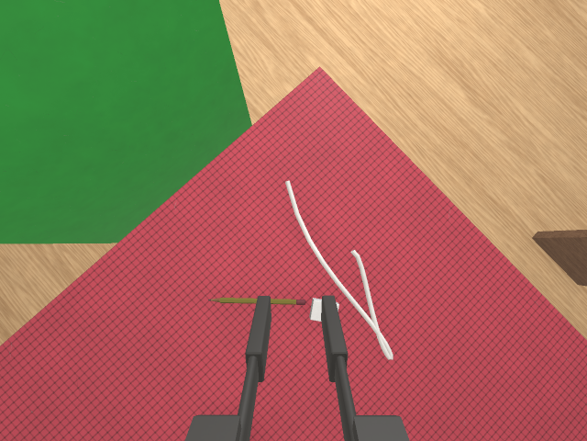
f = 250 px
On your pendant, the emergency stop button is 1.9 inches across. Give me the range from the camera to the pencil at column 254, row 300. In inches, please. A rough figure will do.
13 inches
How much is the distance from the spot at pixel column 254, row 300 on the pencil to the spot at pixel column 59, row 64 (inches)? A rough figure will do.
18 inches
